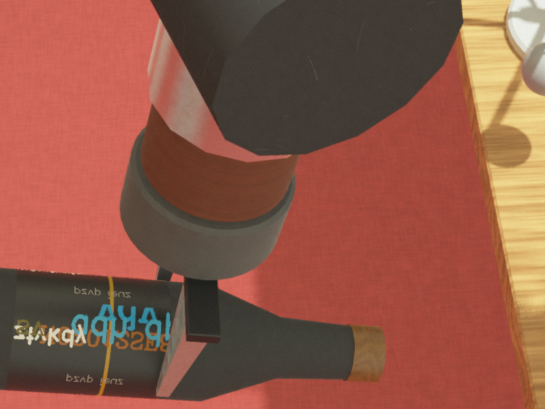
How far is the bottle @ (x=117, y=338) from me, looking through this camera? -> 64.8 centimeters
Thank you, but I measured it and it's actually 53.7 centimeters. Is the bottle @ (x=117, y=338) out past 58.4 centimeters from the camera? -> no
